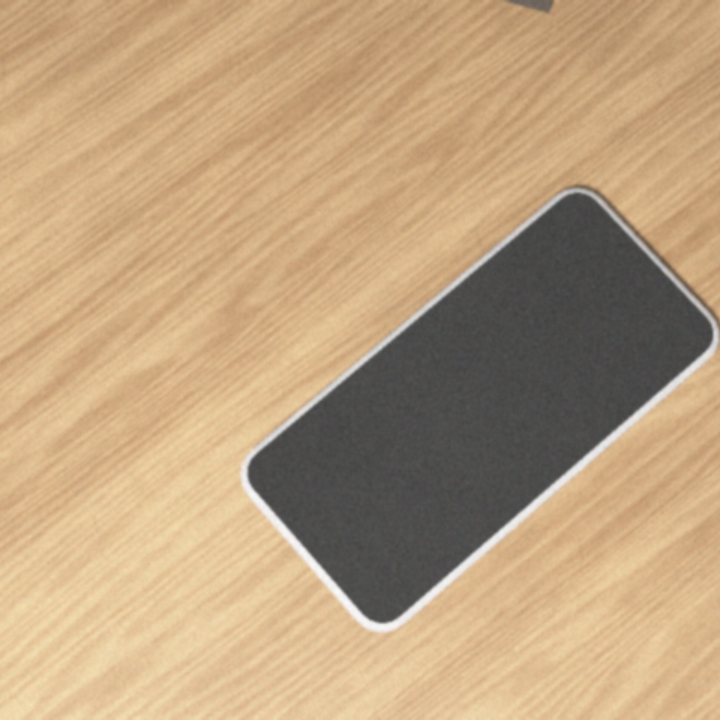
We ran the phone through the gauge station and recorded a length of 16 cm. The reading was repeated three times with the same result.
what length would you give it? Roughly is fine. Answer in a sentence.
The longest visible dimension of the phone is 16 cm.
